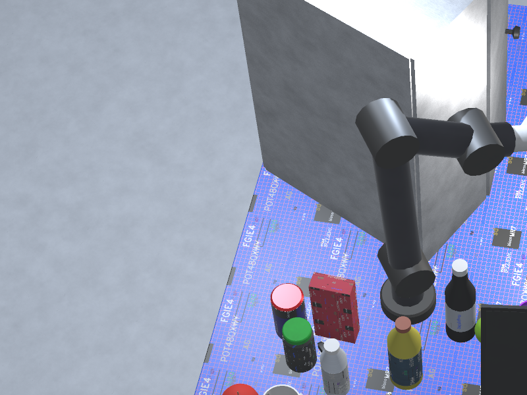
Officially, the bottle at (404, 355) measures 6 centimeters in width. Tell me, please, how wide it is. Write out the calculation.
True span = 6.0 cm (as stated)
There's nothing to calculate: the width is 6.0 cm.
